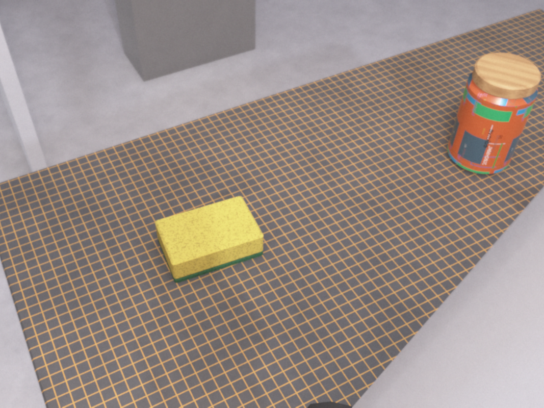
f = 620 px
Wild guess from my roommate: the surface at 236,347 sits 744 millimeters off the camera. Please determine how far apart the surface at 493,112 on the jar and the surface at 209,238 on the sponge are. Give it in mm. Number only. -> 317
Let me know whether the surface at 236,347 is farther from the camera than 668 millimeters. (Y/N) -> N
